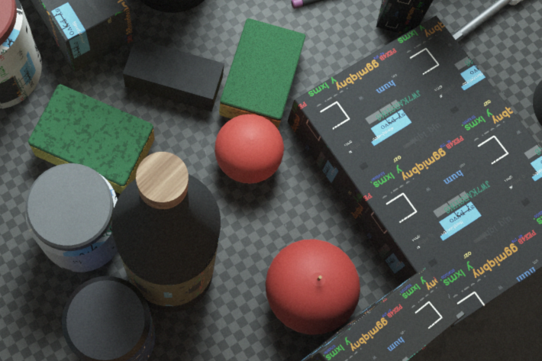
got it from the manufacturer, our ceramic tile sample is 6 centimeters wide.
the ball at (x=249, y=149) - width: 6 centimeters
